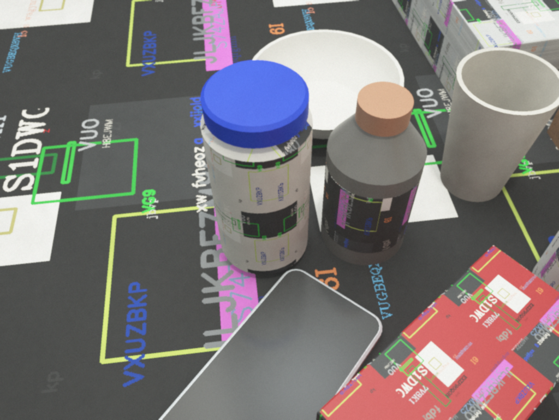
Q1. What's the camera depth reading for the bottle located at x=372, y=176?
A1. 11.8 in

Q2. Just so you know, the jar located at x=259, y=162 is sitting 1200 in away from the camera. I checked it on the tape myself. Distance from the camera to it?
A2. 1200 in can't be right. It looks like about 10.7 in.

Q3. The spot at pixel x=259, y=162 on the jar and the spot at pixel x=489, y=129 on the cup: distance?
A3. 6.2 in

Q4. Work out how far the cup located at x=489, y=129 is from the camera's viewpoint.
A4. 13.1 in

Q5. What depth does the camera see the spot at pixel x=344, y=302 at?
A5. 13.3 in

